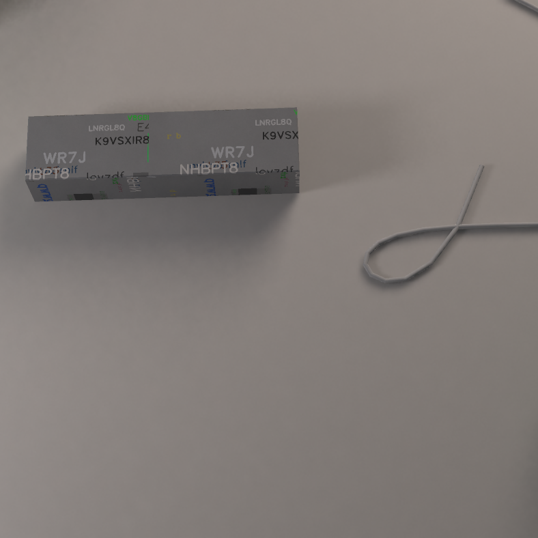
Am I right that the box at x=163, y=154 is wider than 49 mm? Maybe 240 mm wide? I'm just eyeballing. Yep.
